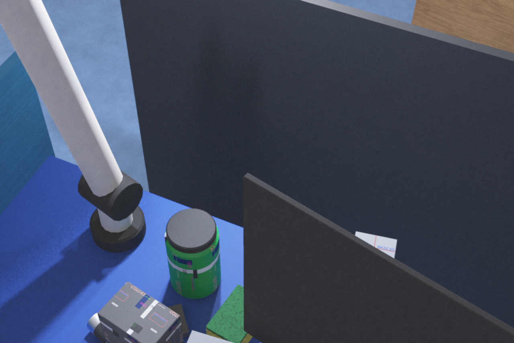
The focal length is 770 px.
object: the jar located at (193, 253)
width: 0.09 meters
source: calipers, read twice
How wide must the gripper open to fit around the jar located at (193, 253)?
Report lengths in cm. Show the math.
True span ≈ 9.0 cm, as given
Answer: 9.0 cm
